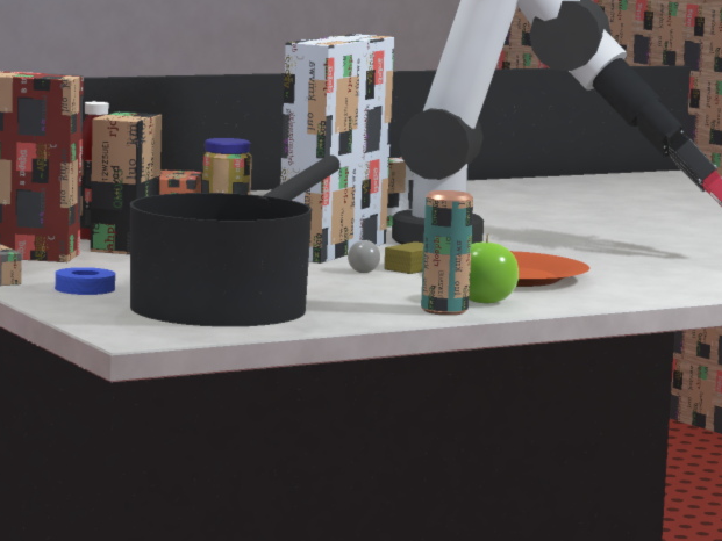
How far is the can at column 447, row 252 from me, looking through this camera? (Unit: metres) 2.6 meters
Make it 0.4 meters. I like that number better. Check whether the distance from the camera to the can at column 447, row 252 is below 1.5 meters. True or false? false
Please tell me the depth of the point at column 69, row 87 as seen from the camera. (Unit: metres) 2.8 meters
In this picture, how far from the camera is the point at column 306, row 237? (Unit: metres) 2.6 meters
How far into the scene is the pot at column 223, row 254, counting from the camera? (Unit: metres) 2.5 meters
